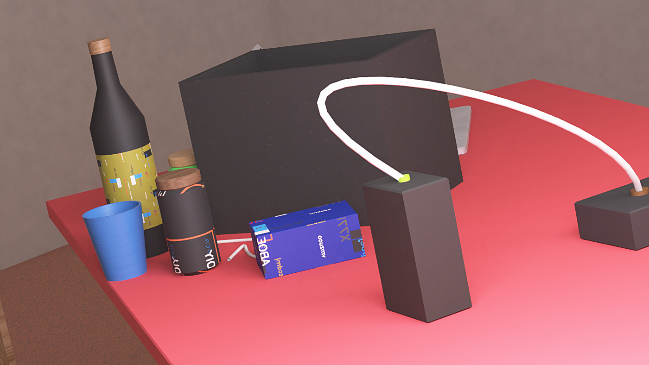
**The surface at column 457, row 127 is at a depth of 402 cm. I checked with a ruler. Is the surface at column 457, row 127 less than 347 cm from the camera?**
No

